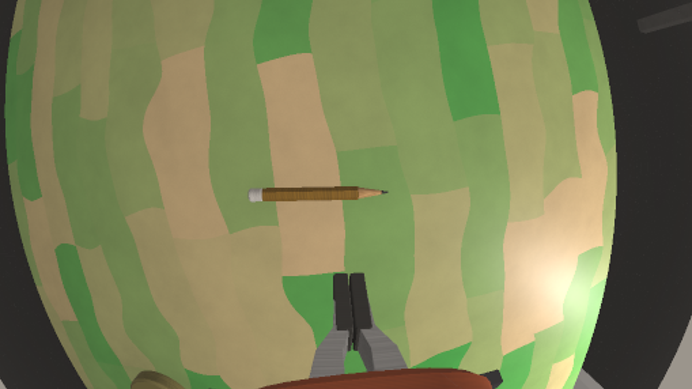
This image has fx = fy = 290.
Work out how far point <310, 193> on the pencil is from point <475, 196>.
Around 14.4 centimetres.
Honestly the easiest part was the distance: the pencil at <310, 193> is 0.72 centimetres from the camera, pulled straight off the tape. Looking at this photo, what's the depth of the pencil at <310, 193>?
That 0.72 centimetres doesn't fit this picture. I'd estimate 22.5 centimetres.
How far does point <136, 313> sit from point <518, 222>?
Approximately 40.9 centimetres.
